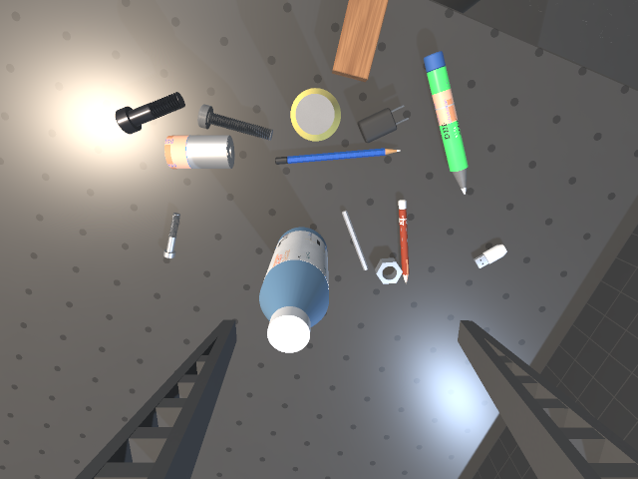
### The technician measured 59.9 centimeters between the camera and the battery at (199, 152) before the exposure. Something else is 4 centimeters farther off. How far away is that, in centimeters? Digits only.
63.9

